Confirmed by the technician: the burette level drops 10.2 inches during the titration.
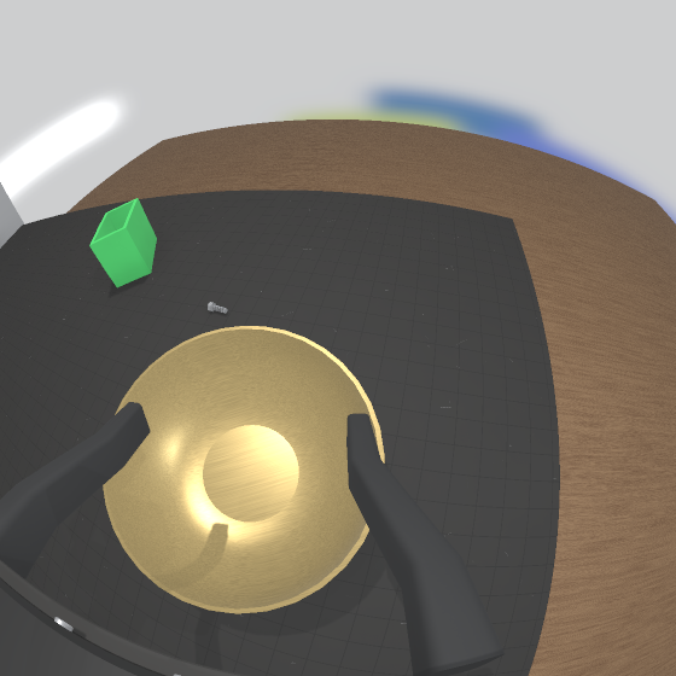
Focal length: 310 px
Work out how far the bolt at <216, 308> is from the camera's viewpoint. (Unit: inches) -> 12.1 inches
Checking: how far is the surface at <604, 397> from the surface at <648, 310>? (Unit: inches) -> 43.4 inches
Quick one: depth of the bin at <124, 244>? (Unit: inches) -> 12.5 inches
